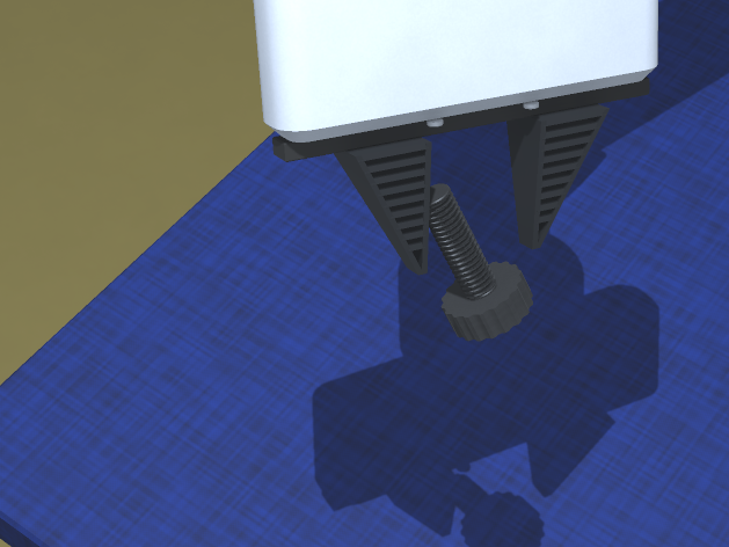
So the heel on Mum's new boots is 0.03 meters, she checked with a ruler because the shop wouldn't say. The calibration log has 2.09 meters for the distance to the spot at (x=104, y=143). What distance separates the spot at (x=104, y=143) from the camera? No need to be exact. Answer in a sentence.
The depth of the spot at (x=104, y=143) is 2.09 meters.
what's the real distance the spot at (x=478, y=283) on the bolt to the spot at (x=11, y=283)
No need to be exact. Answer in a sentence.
The straight-line distance between the spot at (x=478, y=283) on the bolt and the spot at (x=11, y=283) is 1.48 meters.
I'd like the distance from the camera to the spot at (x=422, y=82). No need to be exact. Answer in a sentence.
The spot at (x=422, y=82) sits 0.49 meters from the camera.
